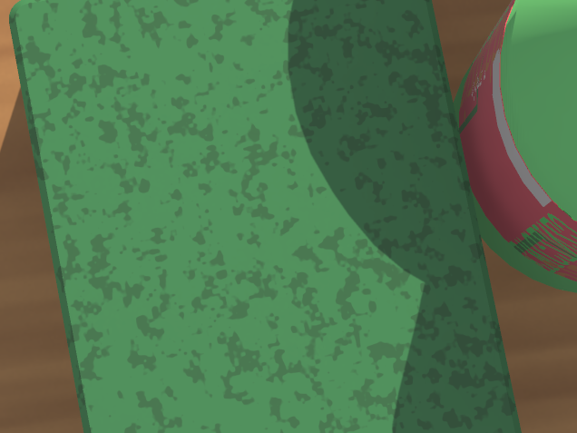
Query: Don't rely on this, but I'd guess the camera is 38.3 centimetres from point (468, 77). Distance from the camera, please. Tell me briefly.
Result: Depth: 29.7 centimetres.
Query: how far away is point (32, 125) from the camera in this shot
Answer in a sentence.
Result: Point (32, 125) sits about 28 centimetres away.
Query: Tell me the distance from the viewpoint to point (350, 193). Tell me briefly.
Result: Approximately 28.1 centimetres.
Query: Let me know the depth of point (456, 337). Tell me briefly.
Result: About 27.9 centimetres from the camera.
